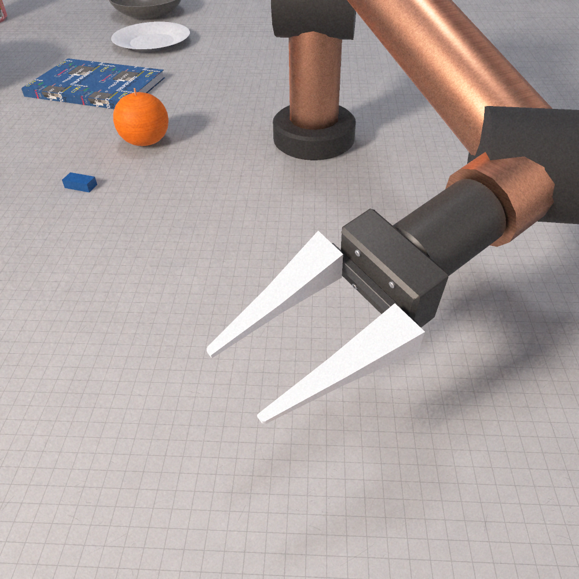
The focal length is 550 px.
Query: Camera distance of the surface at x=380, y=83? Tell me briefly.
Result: About 936 millimeters from the camera.
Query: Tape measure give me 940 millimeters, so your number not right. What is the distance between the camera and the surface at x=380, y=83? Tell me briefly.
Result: Based on your figure, 940 millimeters.
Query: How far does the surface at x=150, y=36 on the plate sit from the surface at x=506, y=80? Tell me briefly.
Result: 882 millimeters
